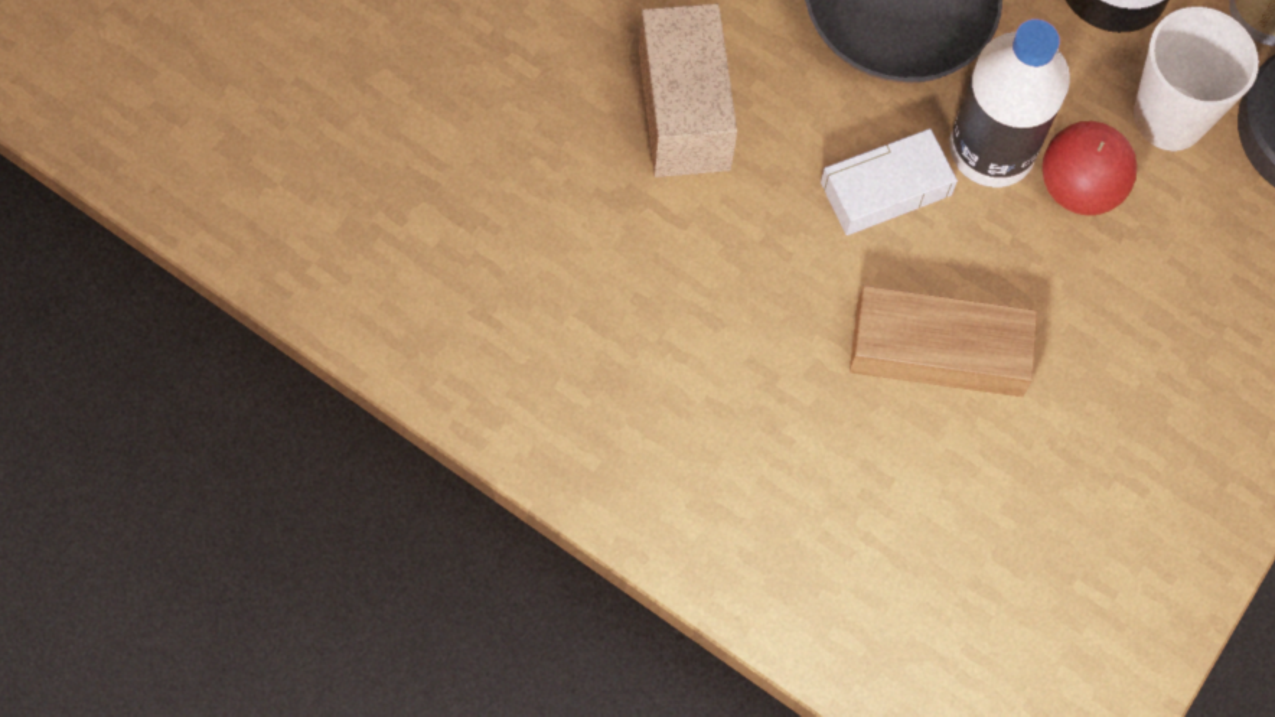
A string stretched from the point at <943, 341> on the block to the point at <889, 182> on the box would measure 0.4 feet.
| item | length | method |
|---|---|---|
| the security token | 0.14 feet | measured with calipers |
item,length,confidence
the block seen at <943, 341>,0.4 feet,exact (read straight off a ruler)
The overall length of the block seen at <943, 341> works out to 0.4 feet.
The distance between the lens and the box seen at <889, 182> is 5.1 feet.
